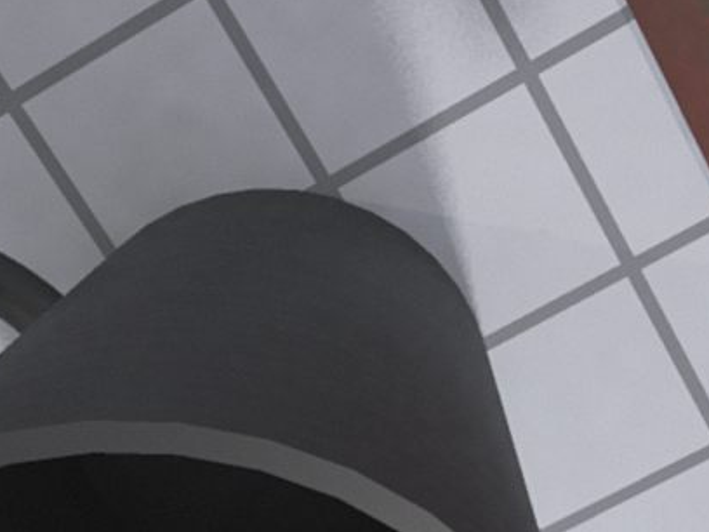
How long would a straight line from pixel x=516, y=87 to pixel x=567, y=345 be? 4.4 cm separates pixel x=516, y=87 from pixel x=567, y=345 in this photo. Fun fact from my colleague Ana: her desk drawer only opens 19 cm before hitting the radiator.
4.4 cm
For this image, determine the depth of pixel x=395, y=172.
15.2 cm
